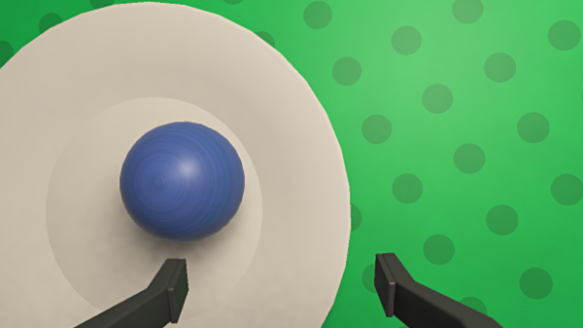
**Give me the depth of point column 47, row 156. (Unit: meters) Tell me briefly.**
The range from the camera to point column 47, row 156 is 0.272 meters.

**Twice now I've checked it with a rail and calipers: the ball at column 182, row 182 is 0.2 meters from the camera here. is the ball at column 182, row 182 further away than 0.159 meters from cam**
yes

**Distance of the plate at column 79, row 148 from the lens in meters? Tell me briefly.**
The camera is separated from the plate at column 79, row 148 by 0.277 meters.

